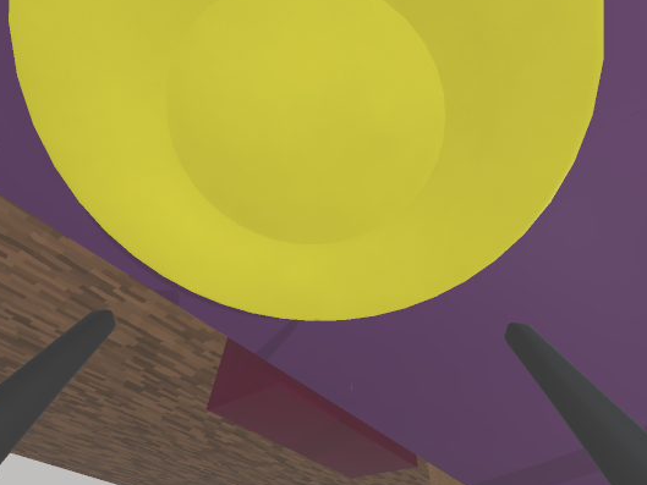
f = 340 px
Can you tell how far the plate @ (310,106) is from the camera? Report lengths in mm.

155 mm.

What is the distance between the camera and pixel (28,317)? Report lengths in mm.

1692 mm.

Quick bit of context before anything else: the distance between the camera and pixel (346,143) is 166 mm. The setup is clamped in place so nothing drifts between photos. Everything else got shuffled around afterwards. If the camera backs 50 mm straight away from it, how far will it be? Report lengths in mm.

216 mm.

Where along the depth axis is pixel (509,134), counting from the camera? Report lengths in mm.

150 mm.

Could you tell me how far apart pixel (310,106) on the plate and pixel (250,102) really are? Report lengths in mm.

27 mm.

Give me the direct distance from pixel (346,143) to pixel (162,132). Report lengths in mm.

90 mm.

